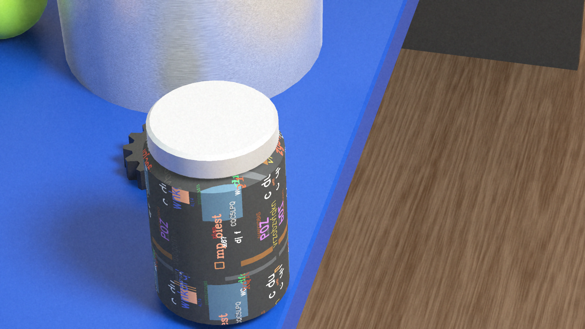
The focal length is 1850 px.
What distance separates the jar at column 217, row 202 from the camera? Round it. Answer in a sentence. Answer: The camera is 91 centimeters from the jar at column 217, row 202.
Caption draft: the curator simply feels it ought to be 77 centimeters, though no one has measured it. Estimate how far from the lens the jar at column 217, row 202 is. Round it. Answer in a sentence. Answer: That's 91 centimeters.
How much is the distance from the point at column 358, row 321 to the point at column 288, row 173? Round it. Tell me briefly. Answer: About 121 centimeters, straight-line.
